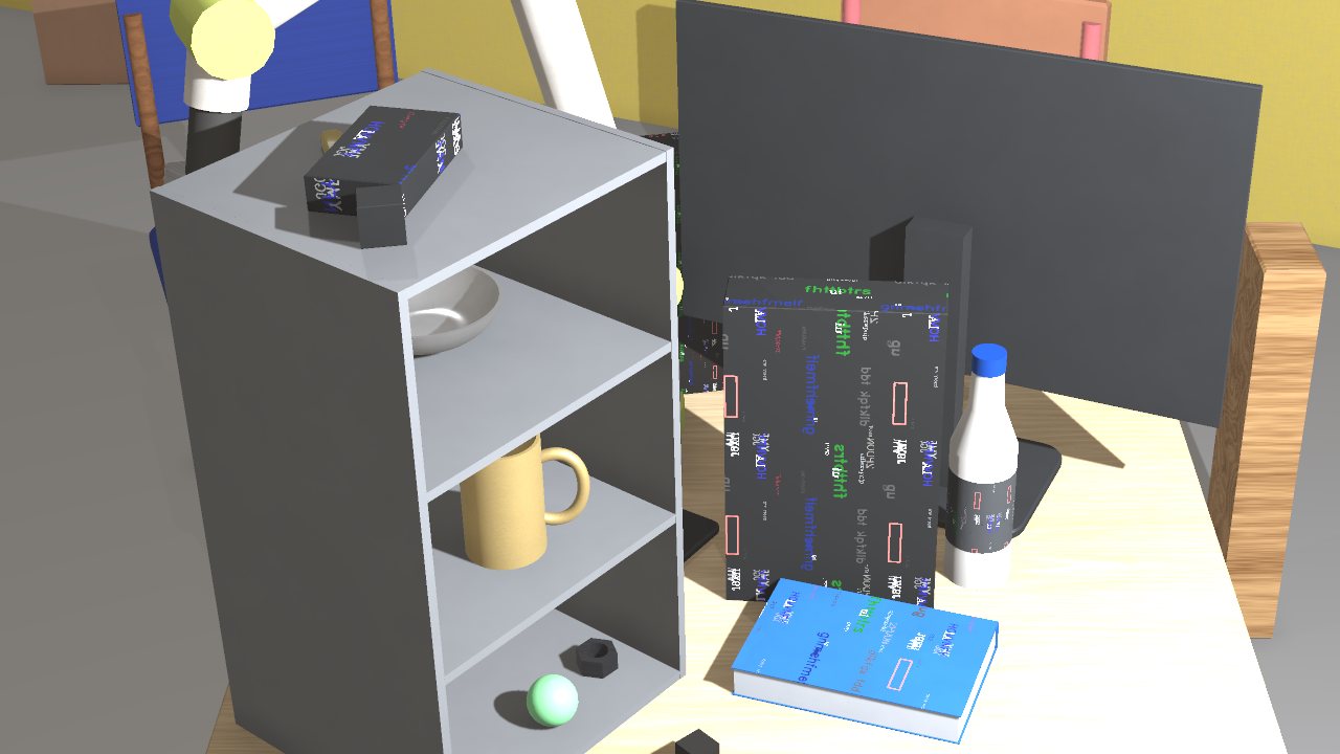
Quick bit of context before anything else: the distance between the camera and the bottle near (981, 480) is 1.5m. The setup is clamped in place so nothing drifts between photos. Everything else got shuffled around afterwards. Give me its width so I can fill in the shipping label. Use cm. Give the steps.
Depth = 150.0 cm, as given
Endpoints: (948, 464), (1015, 468)
Apparent span = sqrt((1015 - 948)^2 + (468 - 464)^2) = 67 px
Focal length: about 2160 px
Actual span = depth * apparent span / focal length = 150.0 * 67 / 2160 = 4.7 cm
